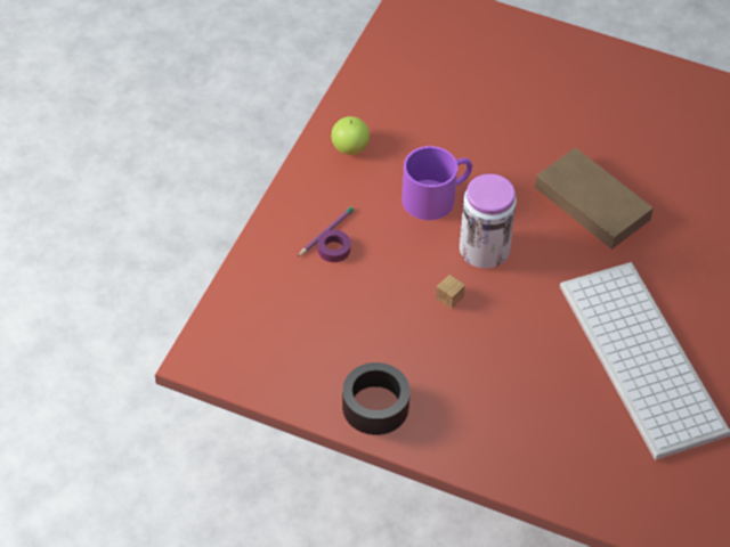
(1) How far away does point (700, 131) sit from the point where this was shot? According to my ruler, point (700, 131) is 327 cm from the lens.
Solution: 327 cm
